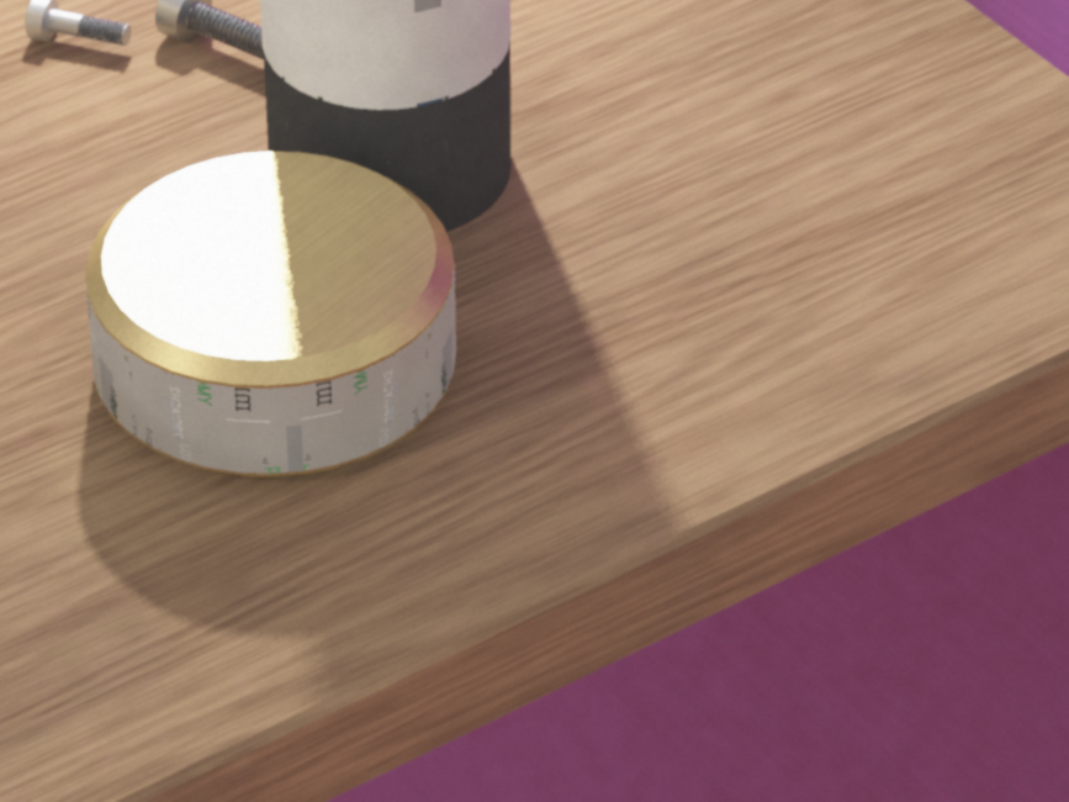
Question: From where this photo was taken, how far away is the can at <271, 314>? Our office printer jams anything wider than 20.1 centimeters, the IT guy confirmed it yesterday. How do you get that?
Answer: True span ≈ 8.3 cm
Opposite edges: (89, 318), (454, 310)
Apparent span = sqrt((454 - 89)^2 + (318 - 310)^2) = 365 px
Focal length ≈ 4720 px
Depth = focal length * true span / apparent span = 4720 * 8.3 / 365 = 107.3 cm
